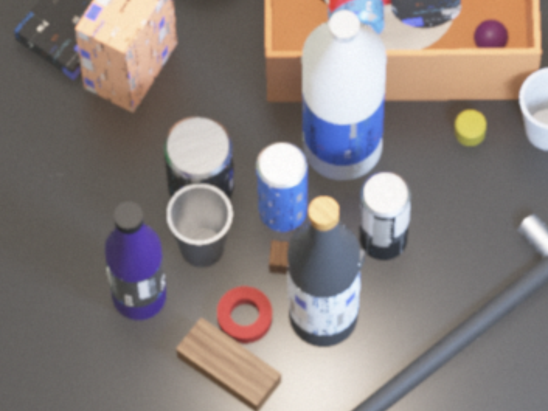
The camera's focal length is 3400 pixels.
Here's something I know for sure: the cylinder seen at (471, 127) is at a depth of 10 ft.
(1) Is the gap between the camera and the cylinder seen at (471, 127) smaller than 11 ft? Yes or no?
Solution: Yes.
